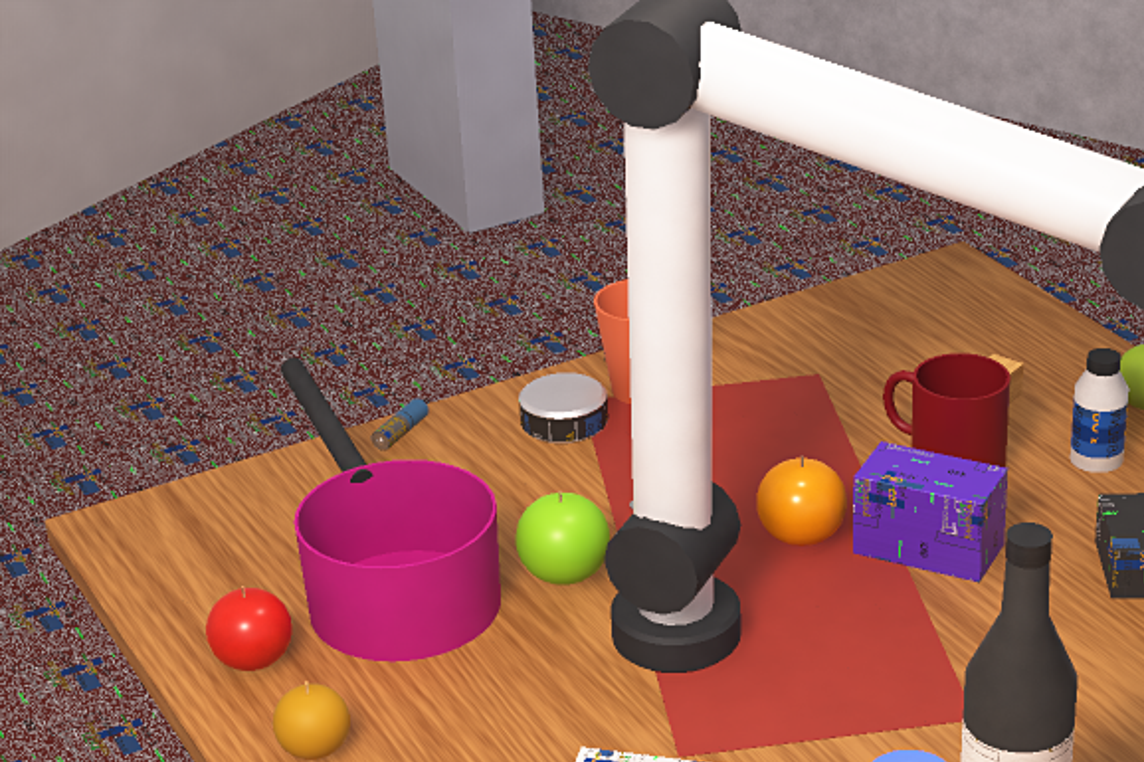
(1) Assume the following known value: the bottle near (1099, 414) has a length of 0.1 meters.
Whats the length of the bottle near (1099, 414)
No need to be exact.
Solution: 0.1 meters
